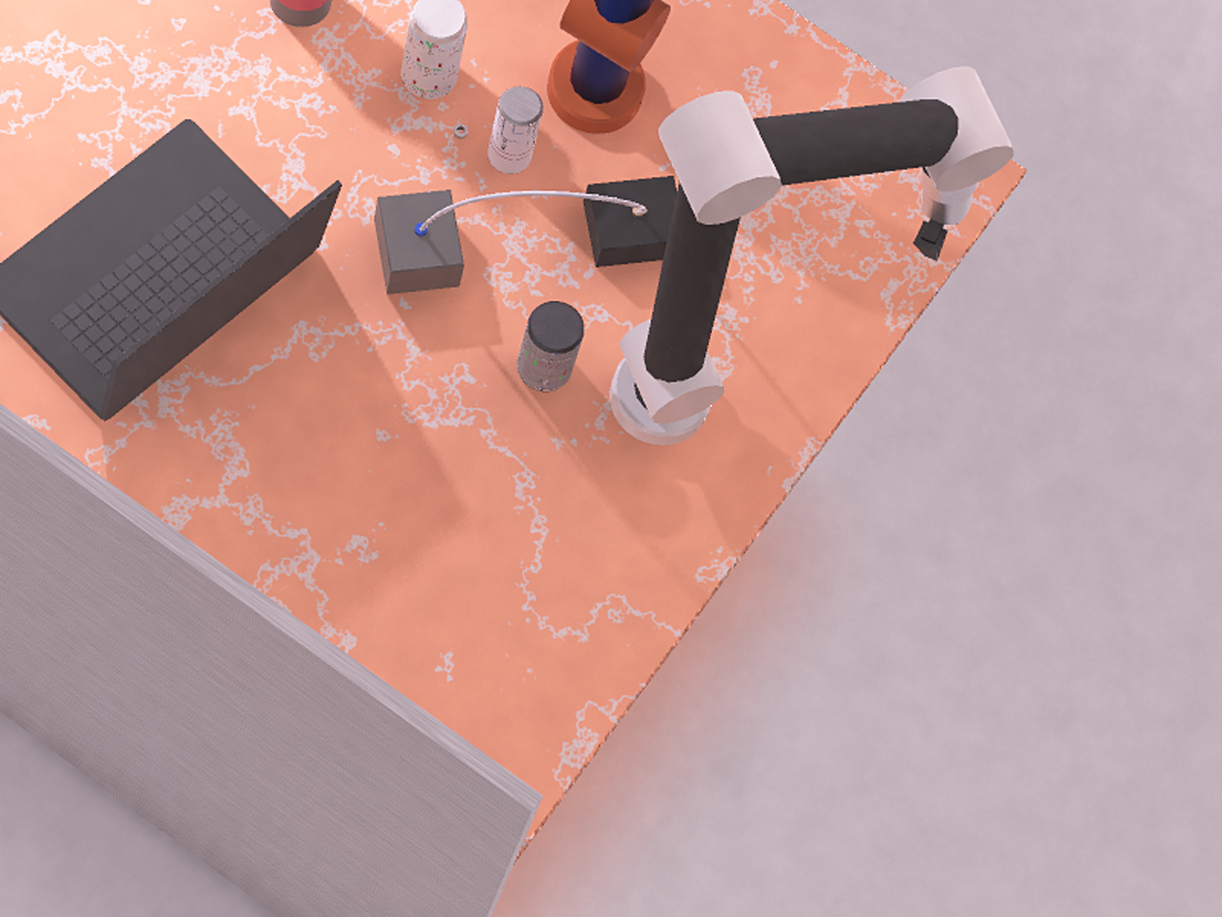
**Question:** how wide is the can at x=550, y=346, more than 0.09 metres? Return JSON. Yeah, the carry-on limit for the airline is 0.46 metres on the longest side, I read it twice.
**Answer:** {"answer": false}

